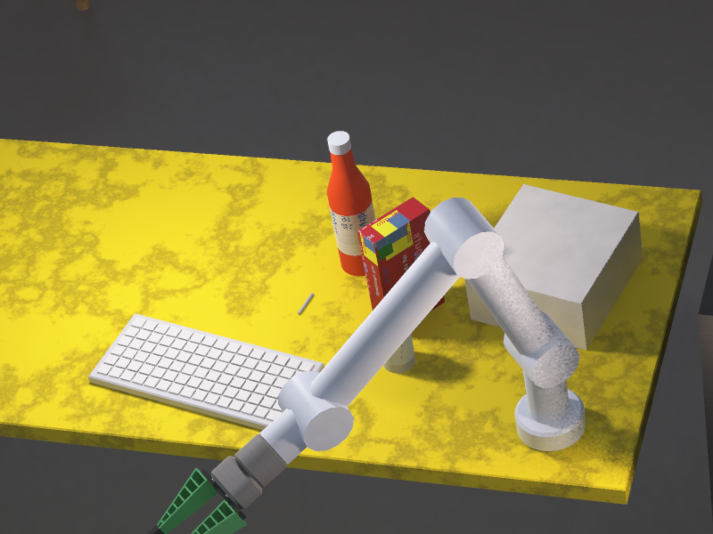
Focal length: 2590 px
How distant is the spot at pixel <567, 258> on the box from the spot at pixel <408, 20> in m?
The direct distance between the spot at pixel <567, 258> on the box and the spot at pixel <408, 20> works out to 1.73 m.
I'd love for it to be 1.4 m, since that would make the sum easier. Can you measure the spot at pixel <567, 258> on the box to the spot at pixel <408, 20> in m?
From the spot at pixel <567, 258> on the box to the spot at pixel <408, 20> it is 1.73 m.
